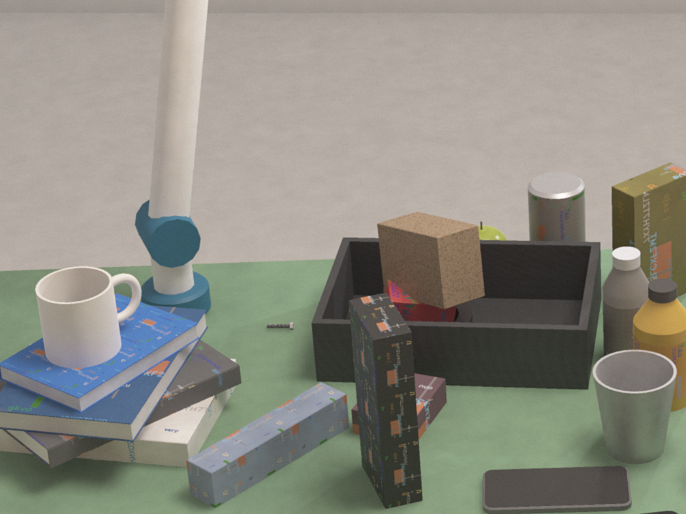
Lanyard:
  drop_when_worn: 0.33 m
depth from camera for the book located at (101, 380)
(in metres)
2.29 m

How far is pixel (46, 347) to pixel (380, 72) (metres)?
3.21 m

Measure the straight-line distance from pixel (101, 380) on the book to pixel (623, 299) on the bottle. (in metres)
0.56 m

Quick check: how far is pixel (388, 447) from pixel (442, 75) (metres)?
3.3 m

